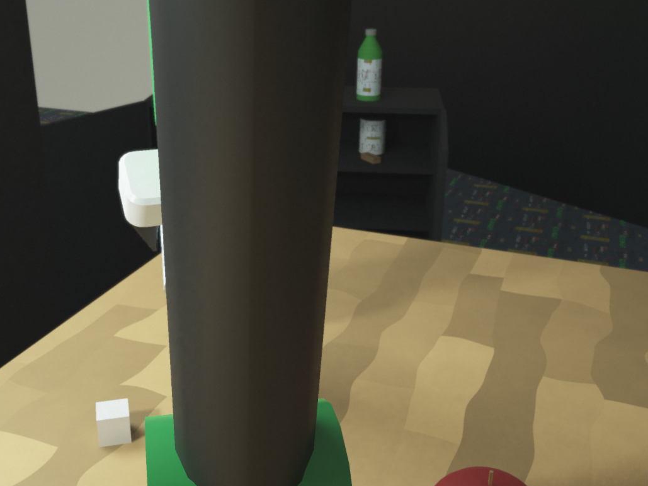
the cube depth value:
64.6 centimeters
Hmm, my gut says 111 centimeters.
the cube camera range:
64.6 centimeters
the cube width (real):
2.6 centimeters
